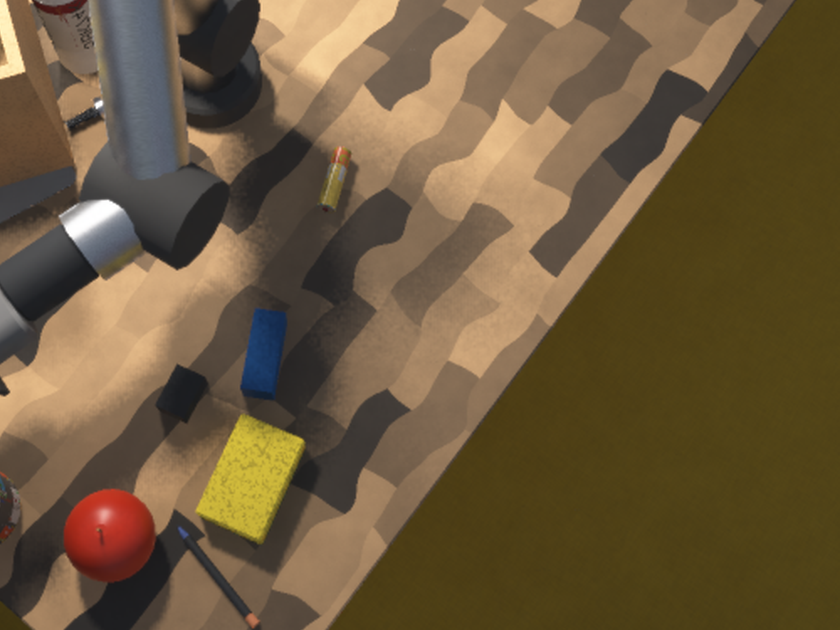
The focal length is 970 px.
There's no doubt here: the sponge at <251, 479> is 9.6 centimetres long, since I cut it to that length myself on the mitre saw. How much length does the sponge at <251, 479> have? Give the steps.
Real span = 9.6 cm (given)
So the length is 9.6 cm.
